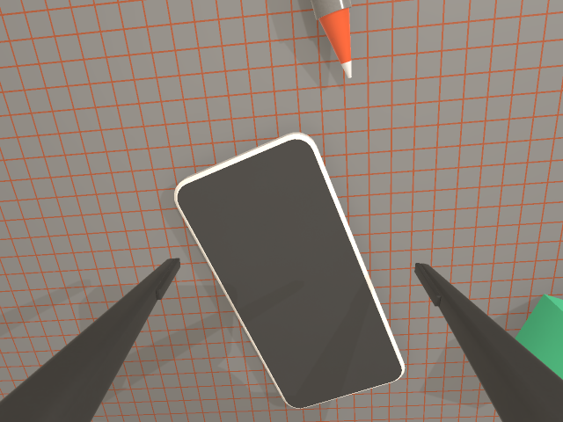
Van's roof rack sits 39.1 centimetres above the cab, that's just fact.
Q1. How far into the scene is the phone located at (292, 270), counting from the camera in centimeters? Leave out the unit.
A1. 19.5

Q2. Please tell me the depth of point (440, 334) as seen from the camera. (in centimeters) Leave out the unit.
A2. 21.4

